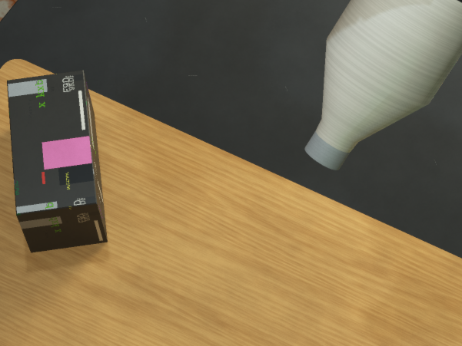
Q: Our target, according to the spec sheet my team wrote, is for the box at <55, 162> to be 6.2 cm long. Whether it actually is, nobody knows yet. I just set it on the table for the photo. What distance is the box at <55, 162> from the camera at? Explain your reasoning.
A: Real size ≈ 15.0 cm
Edge pixels: (46, 75), (64, 247)
Size in the image = √((64 - 46)² + (247 - 75)²) = 173 px
Focal length ≈ 1430 px
Distance = focal length · real size / size in the image = 1430 · 15.0 / 173 = 124.0 cm
